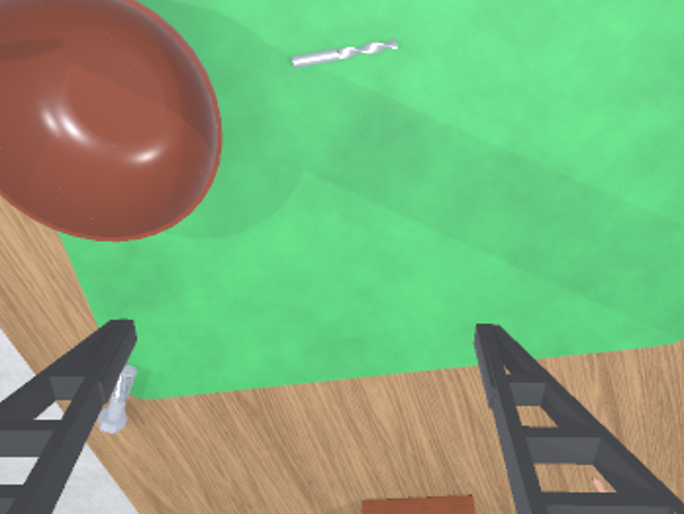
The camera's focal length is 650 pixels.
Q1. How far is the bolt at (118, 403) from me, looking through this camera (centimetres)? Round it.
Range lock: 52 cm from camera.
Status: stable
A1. 52 cm

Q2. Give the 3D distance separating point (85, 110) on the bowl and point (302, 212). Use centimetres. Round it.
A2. 15 cm

